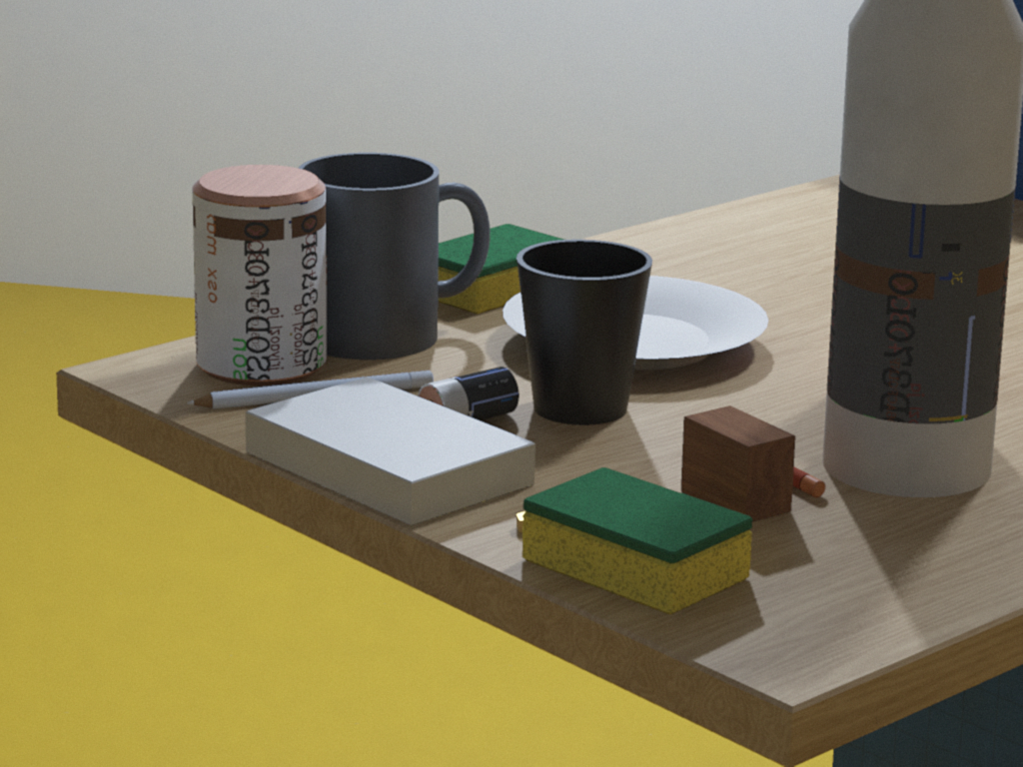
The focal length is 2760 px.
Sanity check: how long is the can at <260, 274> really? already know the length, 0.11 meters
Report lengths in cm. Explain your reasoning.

Physical size ≈ 11.0 cm, as given
There's nothing to calculate: the length is 11.0 cm.
